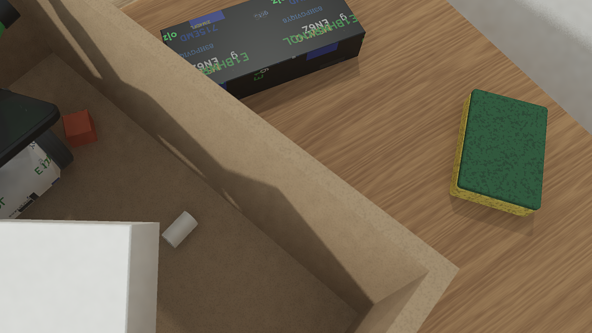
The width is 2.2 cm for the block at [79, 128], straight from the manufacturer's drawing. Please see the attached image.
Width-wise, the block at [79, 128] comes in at 2.2 cm.
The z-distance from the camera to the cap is 33.7 cm.
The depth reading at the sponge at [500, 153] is 35.3 cm.
